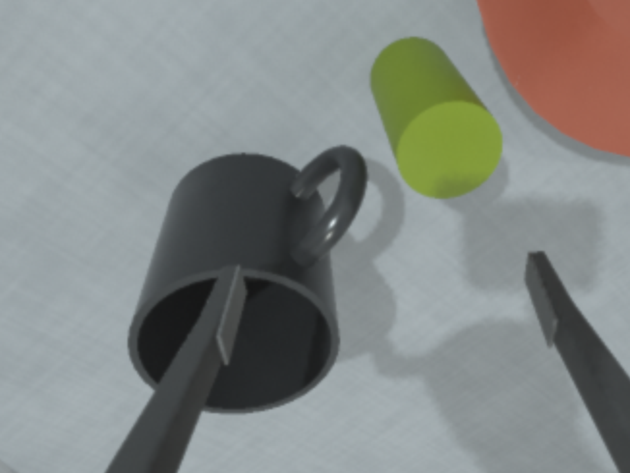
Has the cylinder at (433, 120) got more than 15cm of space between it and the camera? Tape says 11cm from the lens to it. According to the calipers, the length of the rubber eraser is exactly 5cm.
Nope.
